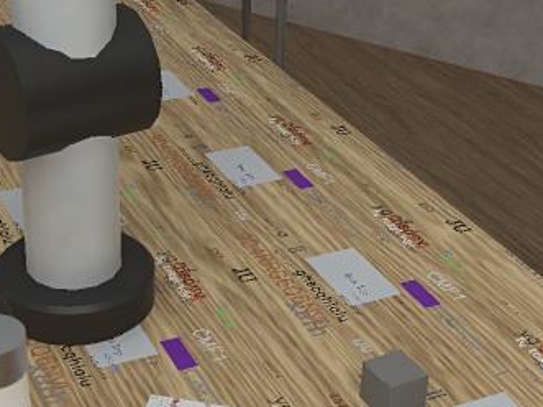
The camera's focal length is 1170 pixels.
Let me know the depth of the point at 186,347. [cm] 86.5 cm
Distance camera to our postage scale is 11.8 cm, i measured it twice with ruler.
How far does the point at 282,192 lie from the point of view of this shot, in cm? 107.8 cm
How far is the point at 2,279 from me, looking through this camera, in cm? 86.8 cm
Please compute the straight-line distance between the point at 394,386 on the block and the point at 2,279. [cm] 30.1 cm
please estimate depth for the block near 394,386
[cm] 78.8 cm
